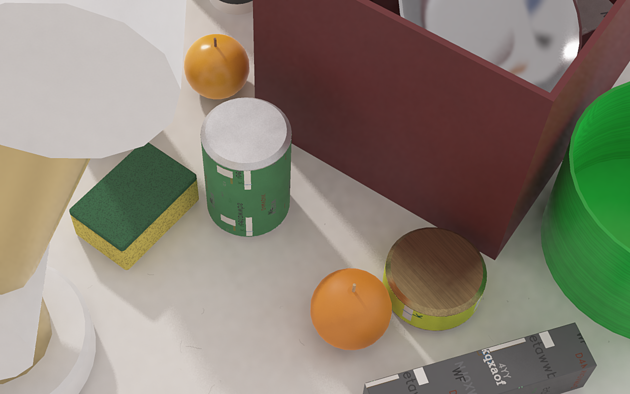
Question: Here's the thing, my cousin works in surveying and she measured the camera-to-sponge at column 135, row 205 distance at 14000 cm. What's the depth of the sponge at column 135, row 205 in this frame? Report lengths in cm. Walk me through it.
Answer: 14000 cm can't be right, so I'll go by the picture.
Real span ~ 10.2 cm
Endpoints: (92, 246), (176, 161)
Span in pixels = sqrt((176 - 92)**2 + (246 - 161)**2) = 120 px
Focal length ~ 1000 px
Distance from the camera = focal length * real span / span in pixels = 1000 * 10.2 / 120 = 85.0 cm
